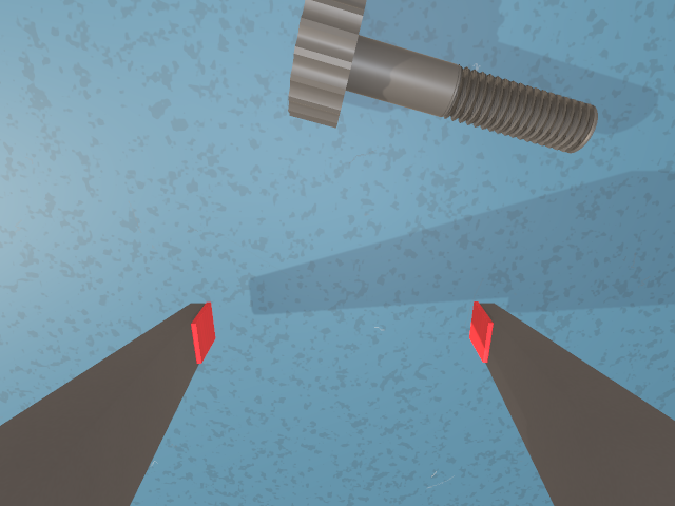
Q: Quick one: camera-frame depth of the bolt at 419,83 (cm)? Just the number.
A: 11.2
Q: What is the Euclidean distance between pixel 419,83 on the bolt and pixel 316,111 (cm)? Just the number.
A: 3.1
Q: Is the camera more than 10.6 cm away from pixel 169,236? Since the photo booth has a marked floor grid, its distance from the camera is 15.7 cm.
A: Yes.
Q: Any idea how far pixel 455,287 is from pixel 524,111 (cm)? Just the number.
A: 7.6
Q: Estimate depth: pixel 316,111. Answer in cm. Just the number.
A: 11.3
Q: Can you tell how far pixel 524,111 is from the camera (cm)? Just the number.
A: 11.4
